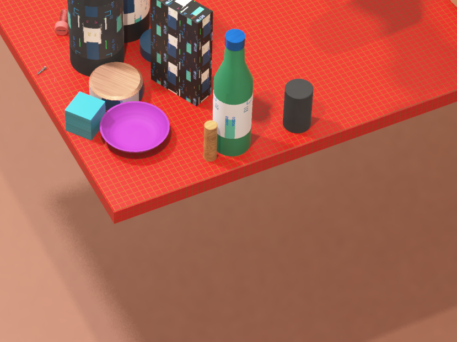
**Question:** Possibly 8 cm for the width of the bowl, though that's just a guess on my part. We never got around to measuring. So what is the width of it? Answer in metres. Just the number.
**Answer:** 0.11

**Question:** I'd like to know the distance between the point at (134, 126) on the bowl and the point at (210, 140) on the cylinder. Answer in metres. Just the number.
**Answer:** 0.14

